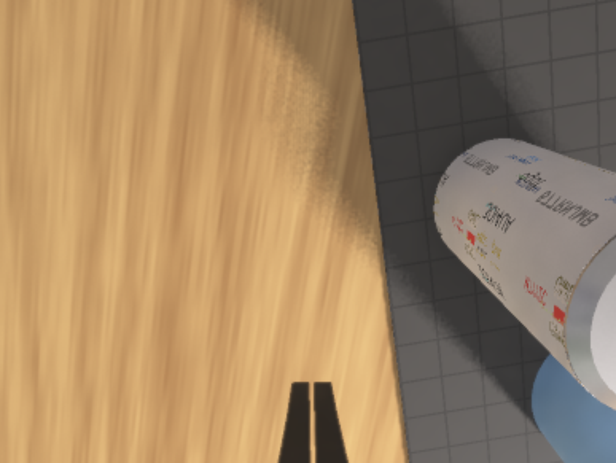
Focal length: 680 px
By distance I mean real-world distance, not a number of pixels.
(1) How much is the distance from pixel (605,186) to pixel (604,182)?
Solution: 0.2 inches
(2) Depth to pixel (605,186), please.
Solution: 7.1 inches
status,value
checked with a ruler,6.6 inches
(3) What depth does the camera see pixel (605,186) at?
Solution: 6.6 inches
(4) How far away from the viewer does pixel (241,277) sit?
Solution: 10.5 inches
